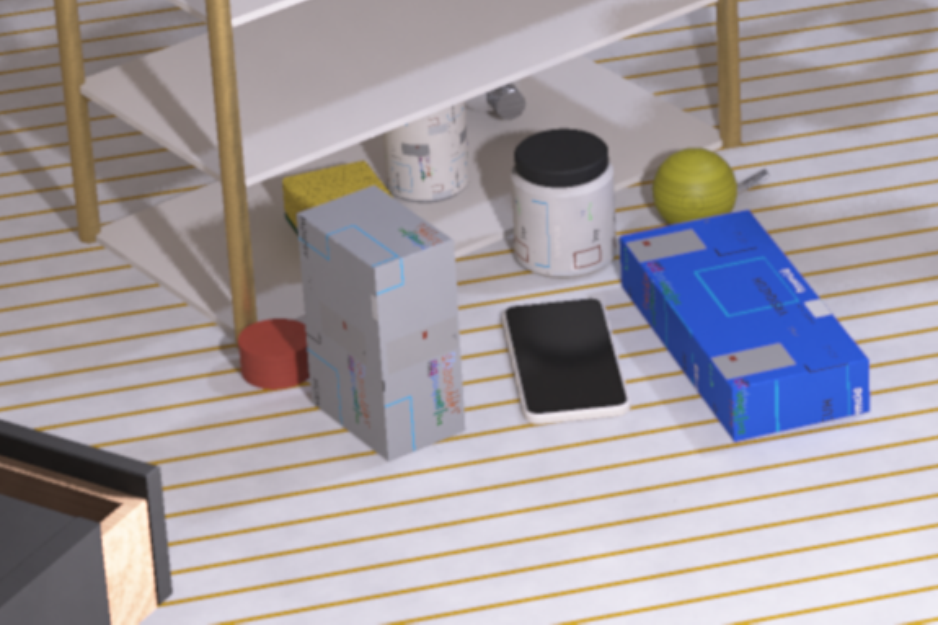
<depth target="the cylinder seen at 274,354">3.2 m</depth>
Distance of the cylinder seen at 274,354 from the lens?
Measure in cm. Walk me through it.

Depth = 320.0 cm (from the question)
So the depth is 320.0 cm.
